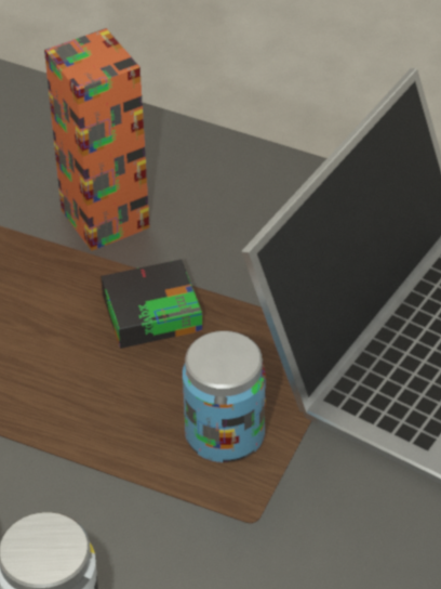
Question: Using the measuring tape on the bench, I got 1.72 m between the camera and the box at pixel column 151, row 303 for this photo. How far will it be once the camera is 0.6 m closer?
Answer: 1.12 m

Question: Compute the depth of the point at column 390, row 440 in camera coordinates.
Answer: 1.62 m

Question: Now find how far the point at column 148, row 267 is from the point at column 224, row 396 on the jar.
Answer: 0.24 m

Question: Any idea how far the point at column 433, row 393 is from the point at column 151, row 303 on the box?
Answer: 0.29 m

